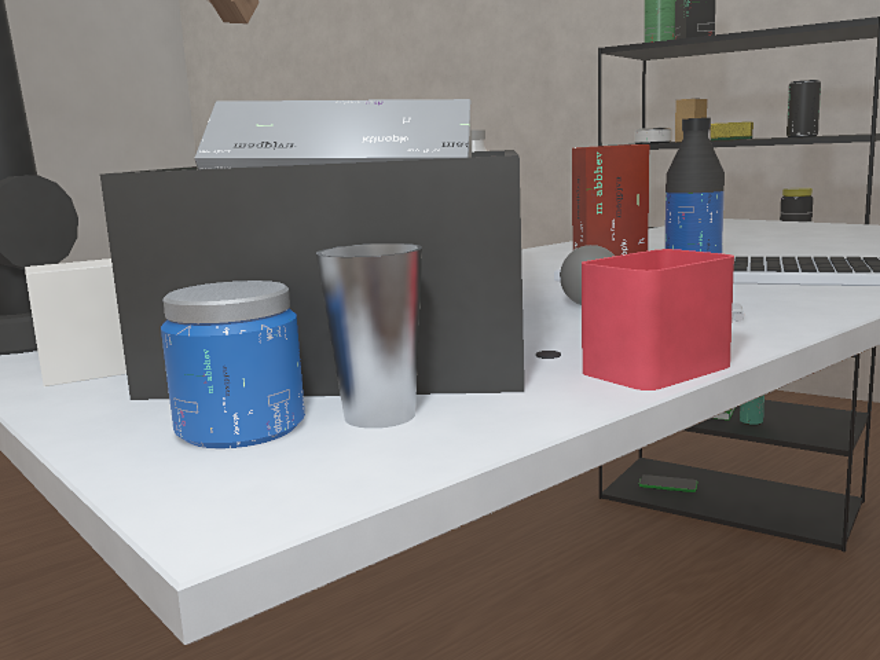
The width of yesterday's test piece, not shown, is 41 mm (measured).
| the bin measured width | 114 mm |
